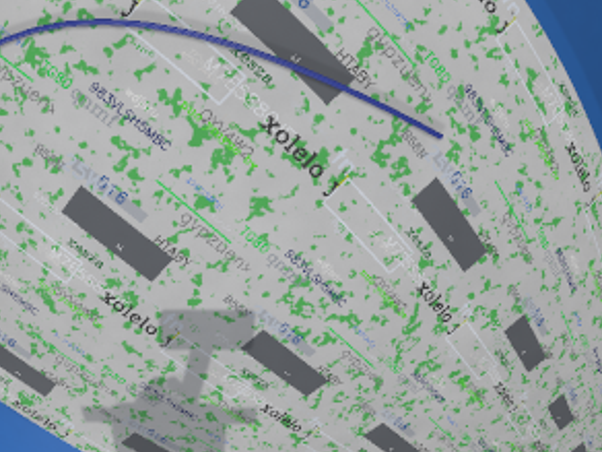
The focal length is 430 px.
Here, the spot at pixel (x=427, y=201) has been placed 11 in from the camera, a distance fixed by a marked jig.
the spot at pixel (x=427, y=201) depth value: 11 in
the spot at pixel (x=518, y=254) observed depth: 12 in
